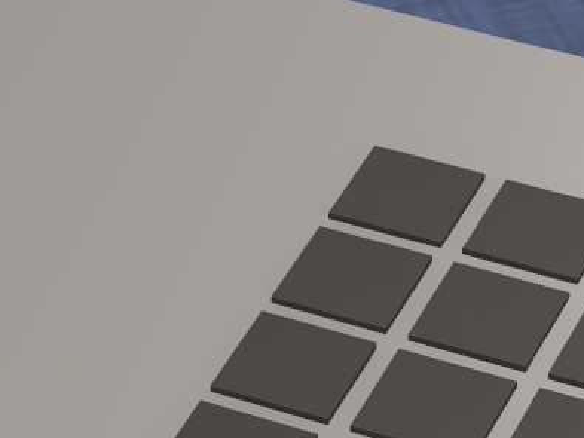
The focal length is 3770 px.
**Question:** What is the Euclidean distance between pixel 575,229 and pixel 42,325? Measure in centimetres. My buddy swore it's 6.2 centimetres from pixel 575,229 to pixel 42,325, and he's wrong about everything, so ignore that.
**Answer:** 7.2 centimetres

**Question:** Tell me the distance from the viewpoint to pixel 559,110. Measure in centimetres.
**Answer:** 51.9 centimetres

